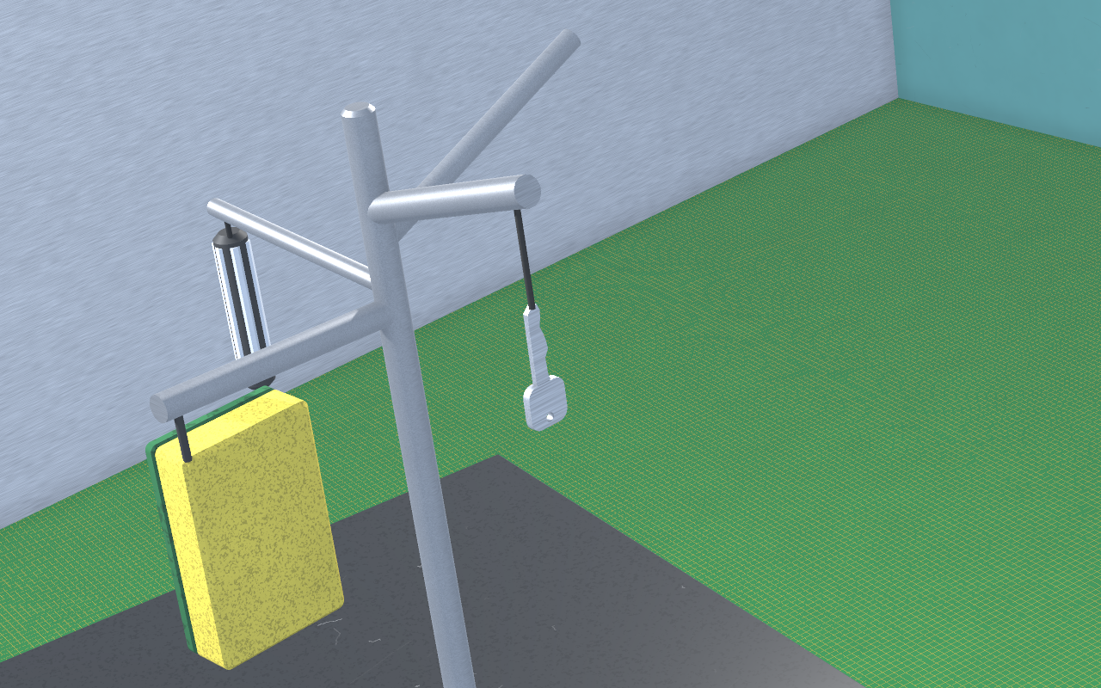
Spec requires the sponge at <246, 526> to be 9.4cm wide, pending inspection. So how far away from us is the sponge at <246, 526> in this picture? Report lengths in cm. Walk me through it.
True span ≈ 6.9 cm
Opposite edges: (166, 545), (327, 510)
Span in pixels = √((327 - 166)² + (545 - 510)²) = 165 px
Focal length ≈ 2760 px
Distance from the camera = focal length · true span / span in pixels = 2760 · 6.9 / 165 = 115.4 cm
